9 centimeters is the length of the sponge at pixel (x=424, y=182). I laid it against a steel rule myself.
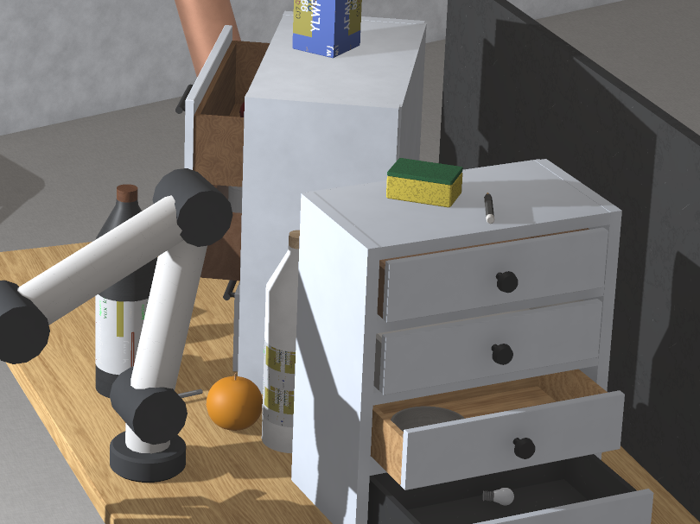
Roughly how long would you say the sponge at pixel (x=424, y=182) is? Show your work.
Physical span ≈ 9.0 cm (your figure)
Answer: 9.0 cm
